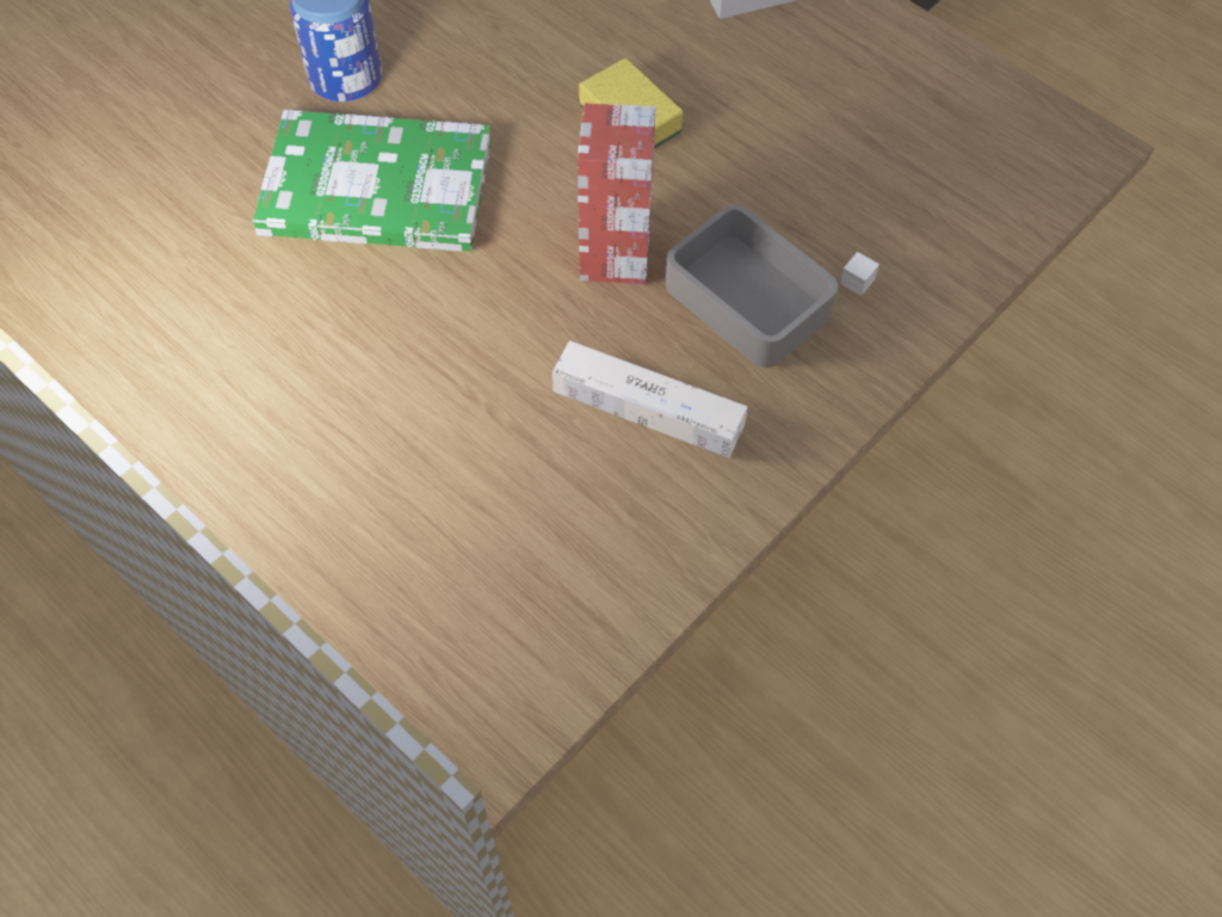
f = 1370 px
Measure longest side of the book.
approx. 25 cm
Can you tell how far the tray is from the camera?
approx. 150 cm
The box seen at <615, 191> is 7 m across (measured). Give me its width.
7 m can't be right. It looks like about 7 cm.
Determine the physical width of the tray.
approx. 17 cm
